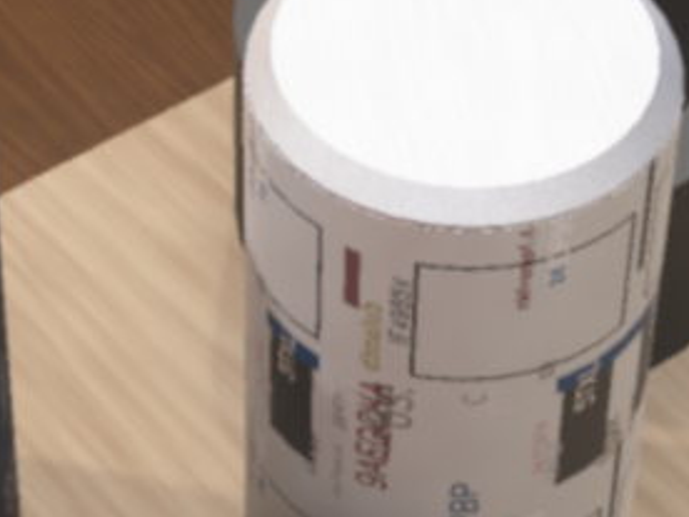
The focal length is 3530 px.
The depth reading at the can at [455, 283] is 51.8 cm.
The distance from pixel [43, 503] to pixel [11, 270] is 5.7 cm.
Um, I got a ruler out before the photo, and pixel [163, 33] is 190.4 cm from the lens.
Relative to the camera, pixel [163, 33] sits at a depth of 190.4 cm.
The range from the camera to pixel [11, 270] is 66.2 cm.
